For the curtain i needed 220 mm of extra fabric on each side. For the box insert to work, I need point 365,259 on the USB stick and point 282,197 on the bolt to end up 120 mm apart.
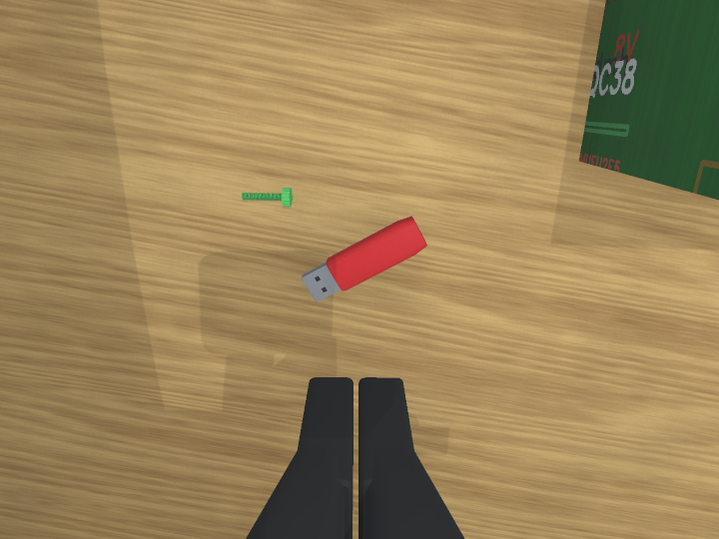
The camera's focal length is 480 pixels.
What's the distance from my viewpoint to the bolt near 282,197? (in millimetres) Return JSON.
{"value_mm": 180}
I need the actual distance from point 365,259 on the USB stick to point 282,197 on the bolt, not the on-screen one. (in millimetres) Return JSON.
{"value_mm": 39}
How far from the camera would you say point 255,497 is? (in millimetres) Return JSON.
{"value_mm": 236}
